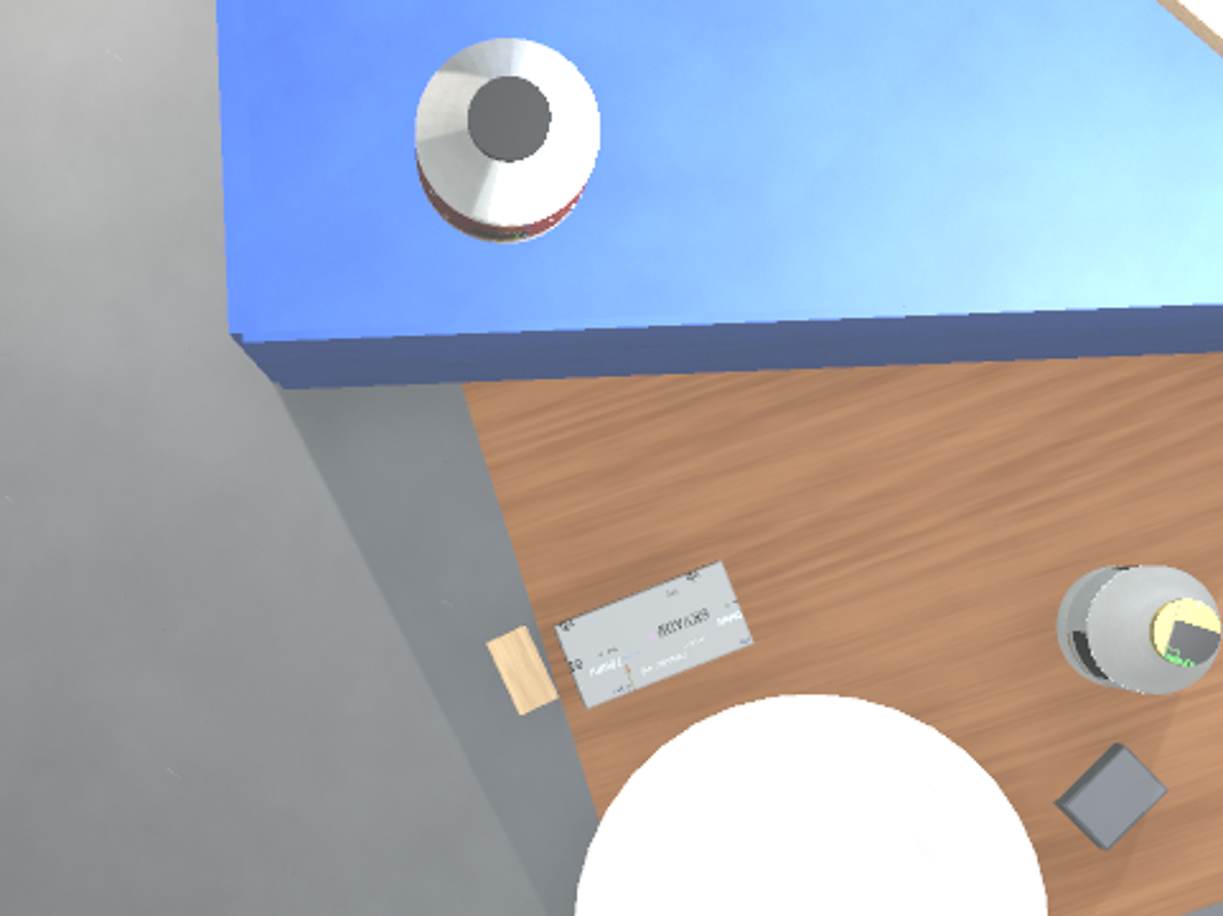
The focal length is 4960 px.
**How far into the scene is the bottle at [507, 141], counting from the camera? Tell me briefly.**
Roughly 1.77 metres from the viewpoint.

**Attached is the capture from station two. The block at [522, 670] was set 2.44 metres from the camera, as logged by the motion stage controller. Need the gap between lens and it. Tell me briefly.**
You said it's 2.44 metres.

